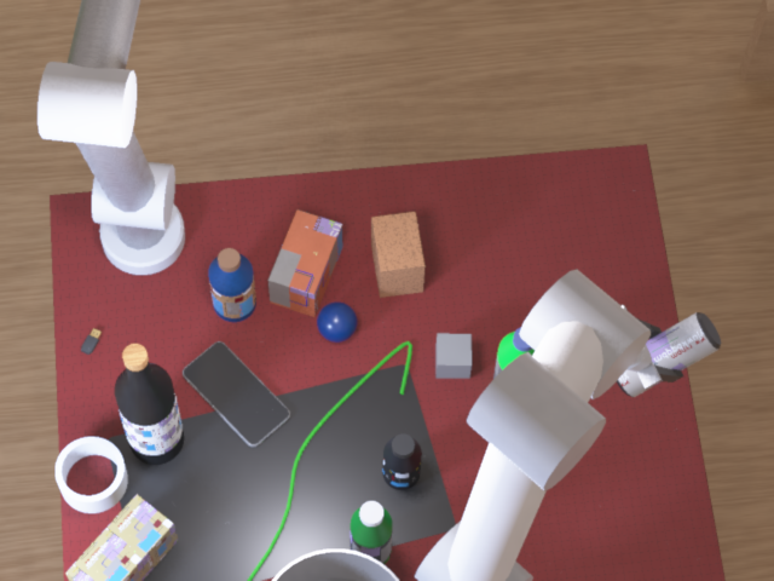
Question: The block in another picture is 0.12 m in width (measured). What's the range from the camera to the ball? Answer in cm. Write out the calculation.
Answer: Actual size ≈ 5.4 cm
Edges: (317, 321), (356, 321)
Apparent size = 356 − 317 = 39 px
Focal length ≈ 1980 px
Depth = focal length × actual size ÷ apparent size = 1980 × 5.4 ÷ 39 = 274.2 cm
